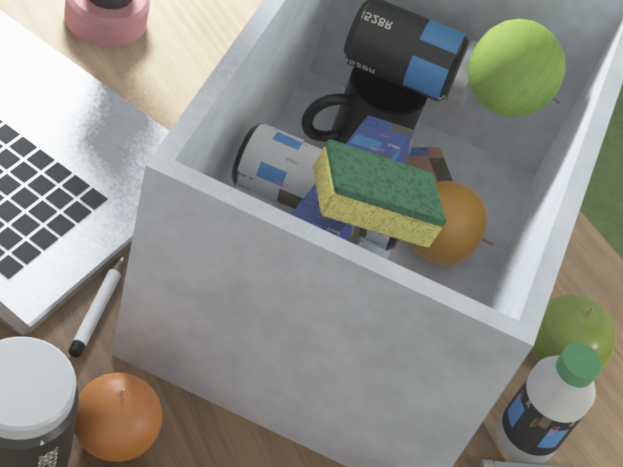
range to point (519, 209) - 1096 mm
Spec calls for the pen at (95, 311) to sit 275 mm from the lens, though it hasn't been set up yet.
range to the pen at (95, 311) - 922 mm
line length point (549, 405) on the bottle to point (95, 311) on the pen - 345 mm
